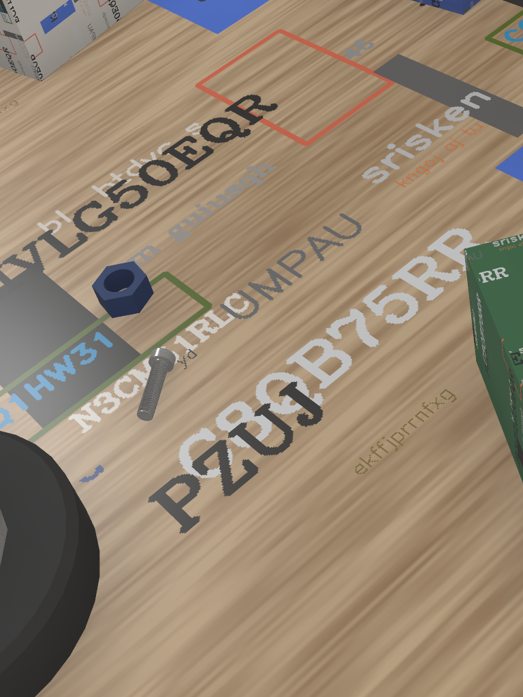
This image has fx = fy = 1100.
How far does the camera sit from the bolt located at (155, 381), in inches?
20.5 inches.

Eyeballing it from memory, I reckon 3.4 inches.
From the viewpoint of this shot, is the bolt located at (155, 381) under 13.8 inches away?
No.

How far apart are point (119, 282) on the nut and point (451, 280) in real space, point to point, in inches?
6.8 inches.

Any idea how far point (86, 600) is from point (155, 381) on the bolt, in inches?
4.6 inches.

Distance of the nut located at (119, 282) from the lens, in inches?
22.8 inches.

